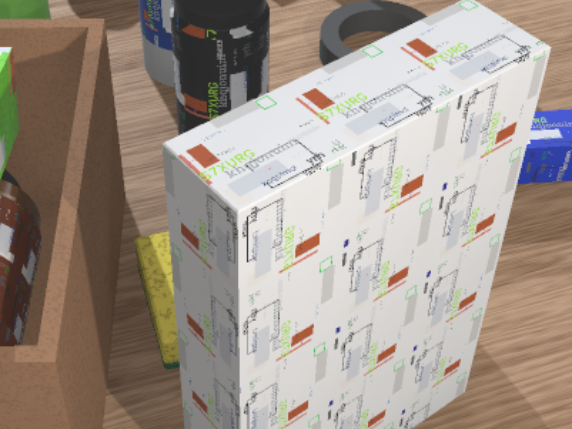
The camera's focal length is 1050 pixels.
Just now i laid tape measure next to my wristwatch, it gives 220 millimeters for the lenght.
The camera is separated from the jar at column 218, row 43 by 797 millimeters.
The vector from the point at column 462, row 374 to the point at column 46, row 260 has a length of 323 millimeters.
